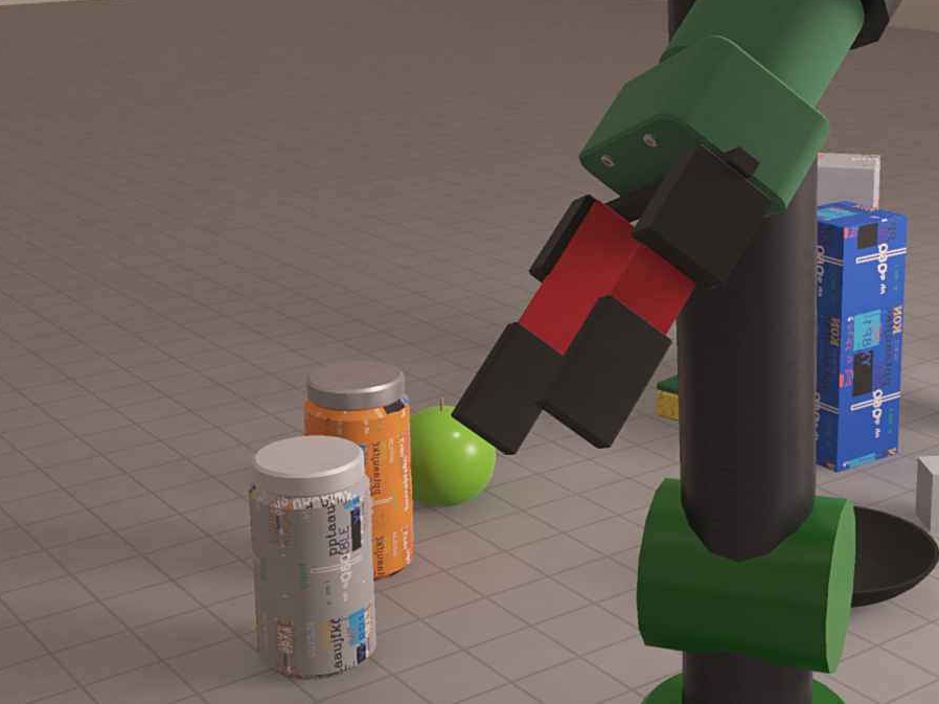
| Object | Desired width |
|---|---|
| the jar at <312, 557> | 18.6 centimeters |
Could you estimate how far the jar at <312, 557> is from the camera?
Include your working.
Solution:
Real size ≈ 6.9 cm
Edges: (253, 559), (371, 555)
Size in the image = √((371 − 253)² + (559 − 555)²) = 118 px
Focal length ≈ 1640 px
Depth = focal length × real size ÷ size in the image = 1640 × 6.9 ÷ 118 = 95.9 cm
